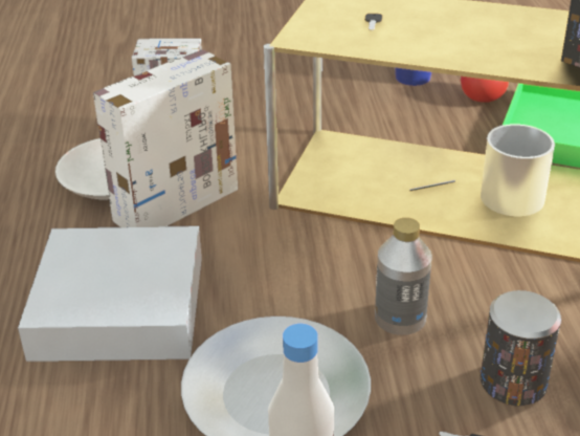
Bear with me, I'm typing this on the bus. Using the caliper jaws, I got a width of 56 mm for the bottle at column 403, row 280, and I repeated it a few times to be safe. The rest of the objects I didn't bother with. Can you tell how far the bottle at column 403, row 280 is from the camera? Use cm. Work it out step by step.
Actual size ≈ 5.6 cm (as stated)
Opposite edges: (377, 274), (429, 278)
Size in the image = √((429 − 377)² + (278 − 274)²) = 52 px
Focal length ≈ 910 px
Depth = focal length × actual size / size in the image = 910 × 5.6 / 52 = 98.0 cm
